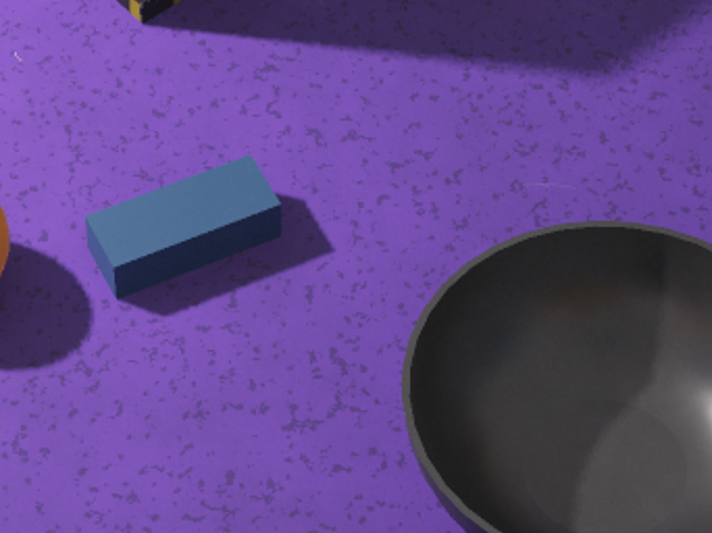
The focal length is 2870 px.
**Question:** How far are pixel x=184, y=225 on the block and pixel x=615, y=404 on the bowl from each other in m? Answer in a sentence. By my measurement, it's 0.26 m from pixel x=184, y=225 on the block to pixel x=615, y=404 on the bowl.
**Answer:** I get 0.26 m.

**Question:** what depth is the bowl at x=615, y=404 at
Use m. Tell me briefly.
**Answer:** Depth: 1.567 m.

